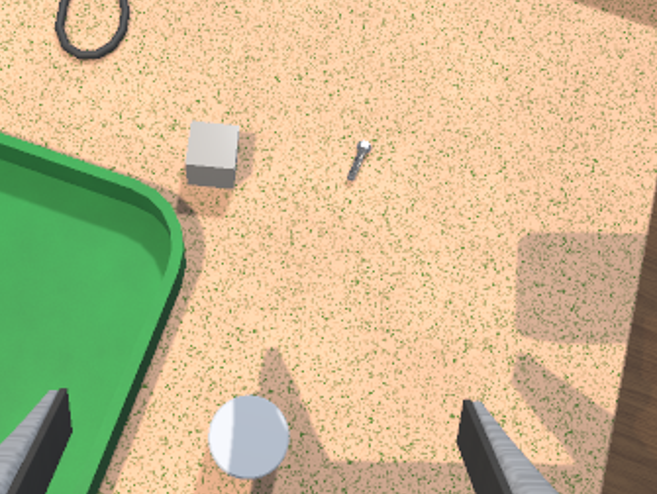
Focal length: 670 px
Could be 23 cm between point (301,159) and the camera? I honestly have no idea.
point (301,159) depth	33 cm.
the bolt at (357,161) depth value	33 cm.
